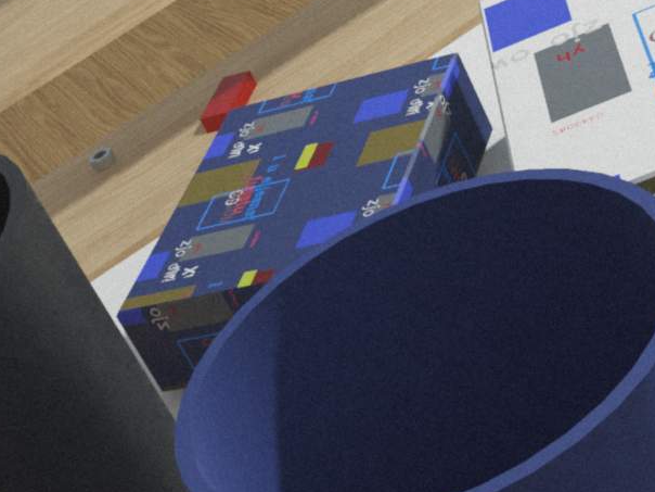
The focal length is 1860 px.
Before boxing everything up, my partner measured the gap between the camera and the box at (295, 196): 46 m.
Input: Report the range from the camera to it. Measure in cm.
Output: Roughly 46 centimeters. The 46 m figure must have the wrong number or unit.
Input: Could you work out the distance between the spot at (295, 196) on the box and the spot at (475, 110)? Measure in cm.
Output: Around 6 centimeters
